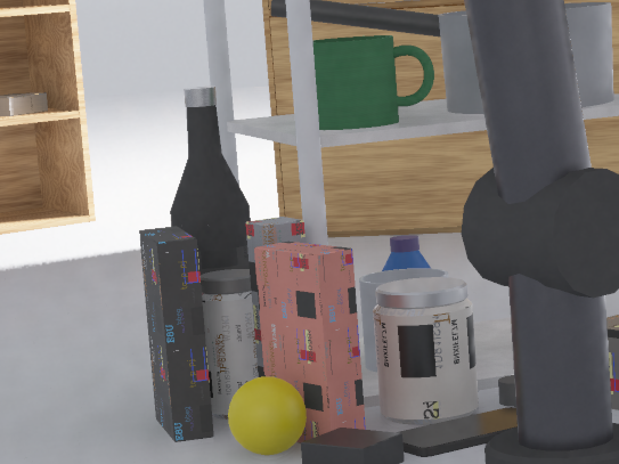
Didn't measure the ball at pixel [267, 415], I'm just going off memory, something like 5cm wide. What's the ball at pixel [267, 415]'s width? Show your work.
Distance from the camera: about 173.4 cm
Opposite edges: (239, 442), (294, 388)
Size in the image = sqrt((294 - 239)^2 + (442 - 388)^2) = 77 px
Focal length: about 2060 px
True size = distance from the camera * size in the image / focal length = 173.4 * 77 / 2060 = 6.5 cm
